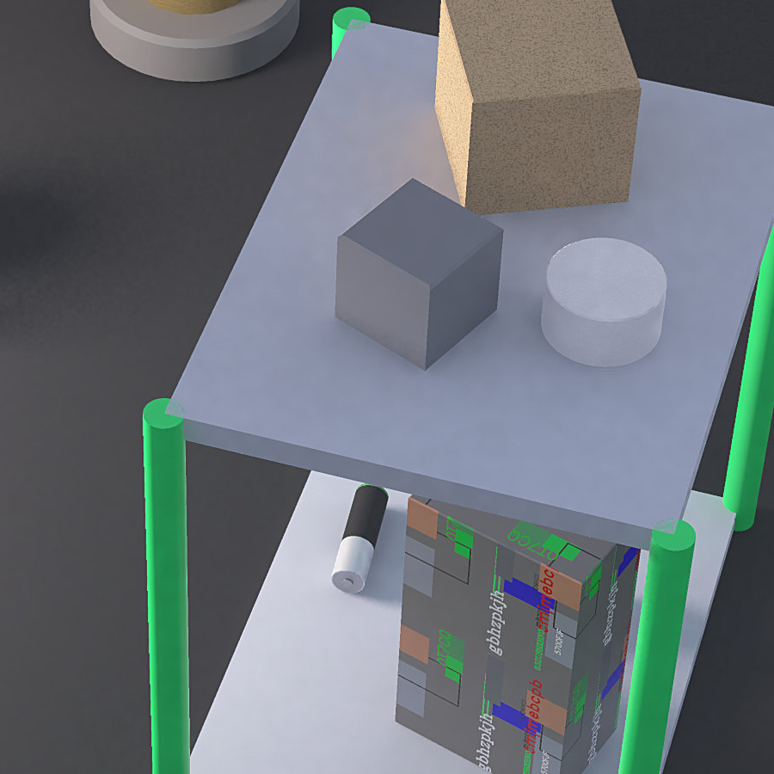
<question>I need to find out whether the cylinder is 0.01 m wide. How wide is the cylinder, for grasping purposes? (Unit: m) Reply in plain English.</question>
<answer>The width across the cylinder works out to 0.05 m.</answer>
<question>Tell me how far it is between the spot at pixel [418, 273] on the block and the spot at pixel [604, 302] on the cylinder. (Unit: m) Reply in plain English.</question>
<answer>The distance from the spot at pixel [418, 273] on the block to the spot at pixel [604, 302] on the cylinder is 0.09 m.</answer>
